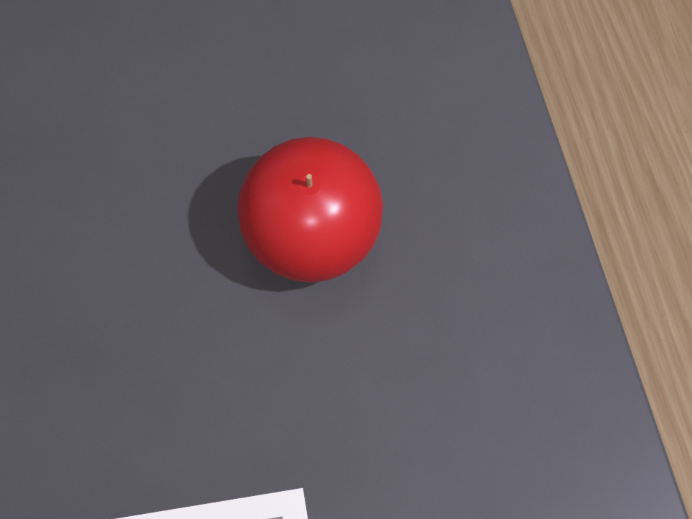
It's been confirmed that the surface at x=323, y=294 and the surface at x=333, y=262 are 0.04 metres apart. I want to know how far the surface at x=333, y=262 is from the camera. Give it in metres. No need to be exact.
about 0.62 metres

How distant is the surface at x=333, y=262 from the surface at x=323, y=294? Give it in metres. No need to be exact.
0.04 metres

